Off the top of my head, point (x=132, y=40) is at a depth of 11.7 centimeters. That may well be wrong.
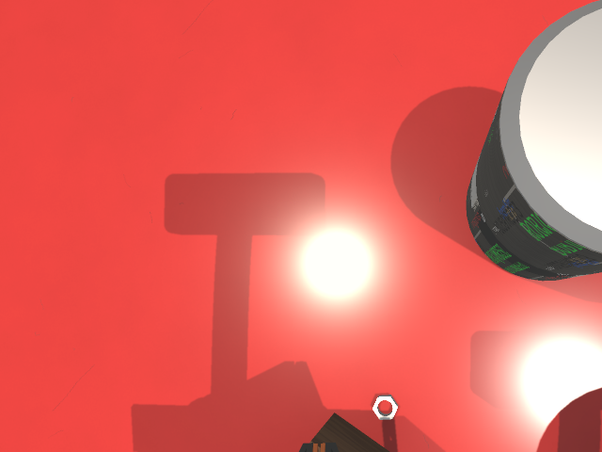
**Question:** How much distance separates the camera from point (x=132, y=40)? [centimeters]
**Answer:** Close to 29.8 centimeters.

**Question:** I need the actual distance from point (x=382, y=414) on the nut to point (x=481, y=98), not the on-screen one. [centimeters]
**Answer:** It's about 15.2 centimeters.

